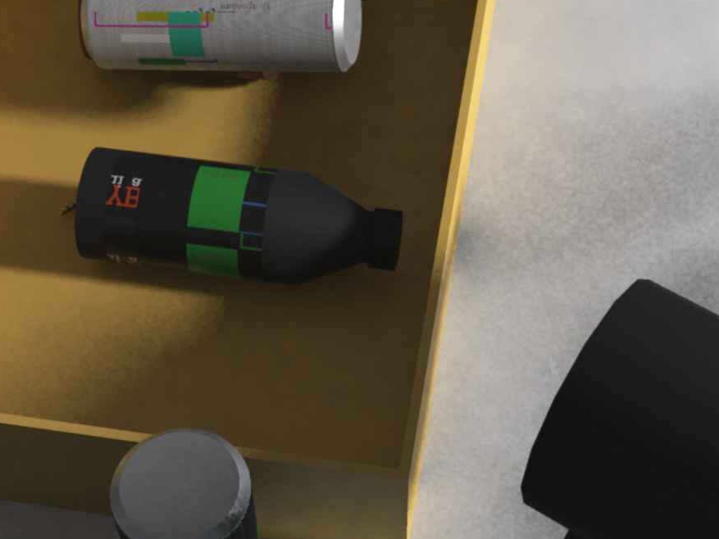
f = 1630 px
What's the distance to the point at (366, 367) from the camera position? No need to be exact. roughly 79 cm
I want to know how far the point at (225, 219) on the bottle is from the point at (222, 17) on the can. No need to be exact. roughly 10 cm
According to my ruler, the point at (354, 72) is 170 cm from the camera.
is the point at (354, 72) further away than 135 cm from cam yes
